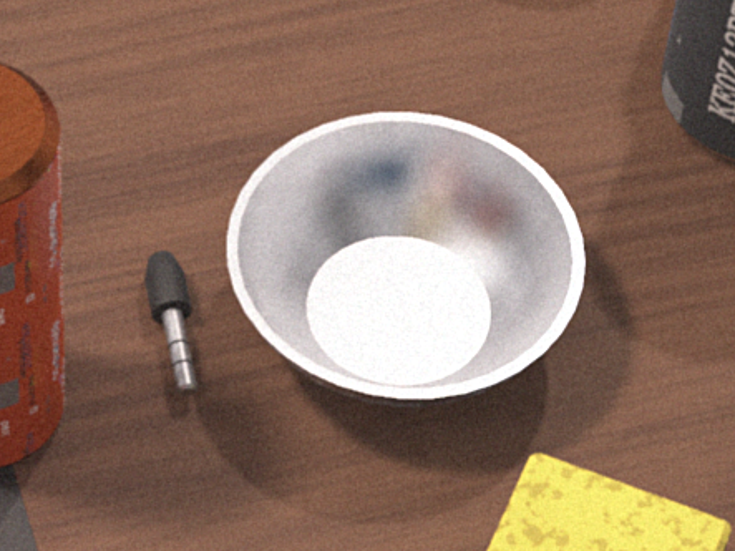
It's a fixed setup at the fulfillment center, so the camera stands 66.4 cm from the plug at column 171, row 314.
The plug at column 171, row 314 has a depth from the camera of 66.4 cm.
